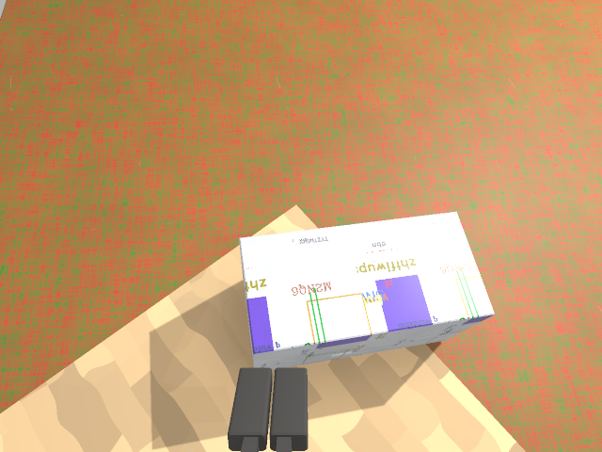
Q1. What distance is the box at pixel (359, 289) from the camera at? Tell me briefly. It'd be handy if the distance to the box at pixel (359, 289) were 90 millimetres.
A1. Estimated at 257 millimetres.

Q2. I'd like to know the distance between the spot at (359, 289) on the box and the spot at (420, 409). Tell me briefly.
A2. About 116 millimetres, straight-line.

